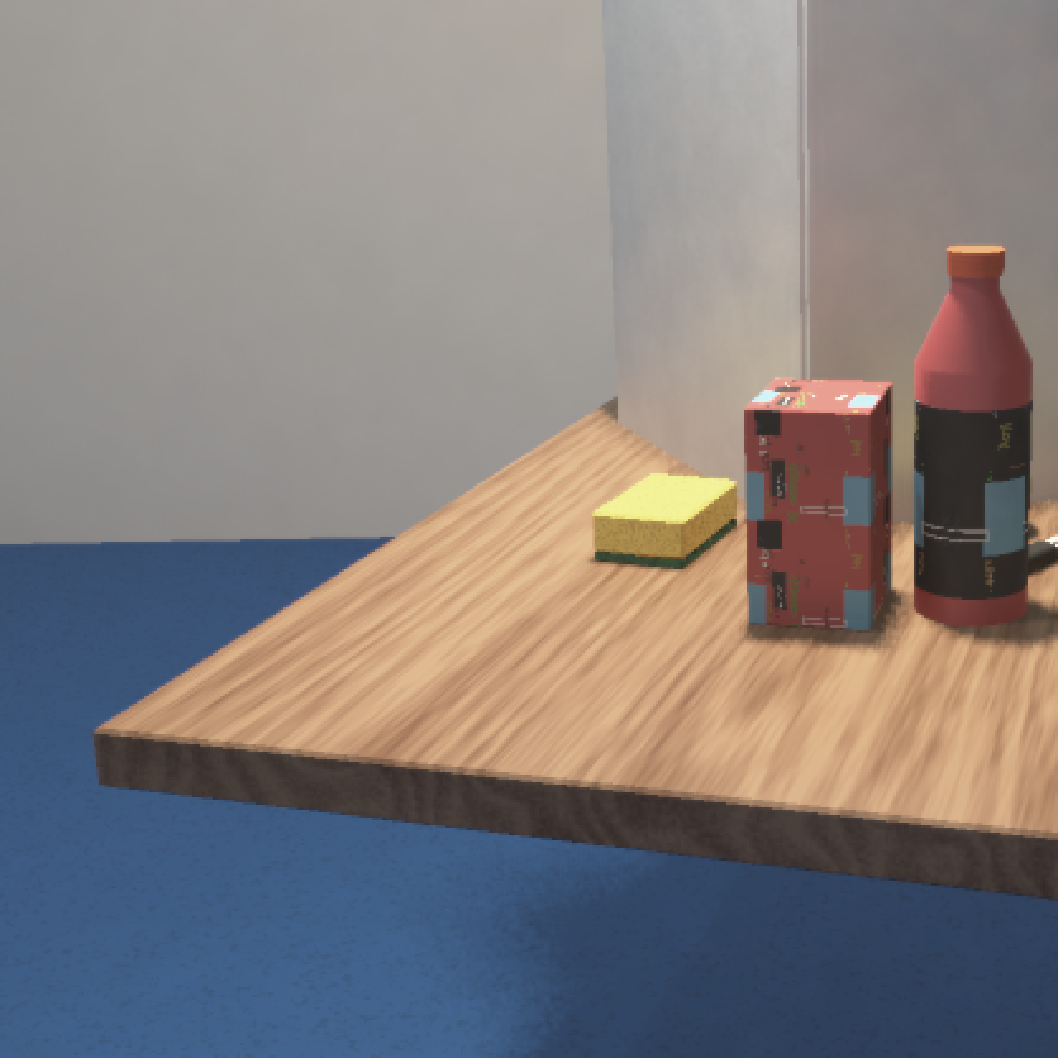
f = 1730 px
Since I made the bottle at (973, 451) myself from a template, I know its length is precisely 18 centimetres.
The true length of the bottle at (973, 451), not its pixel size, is 18 centimetres.
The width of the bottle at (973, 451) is 5 centimetres.
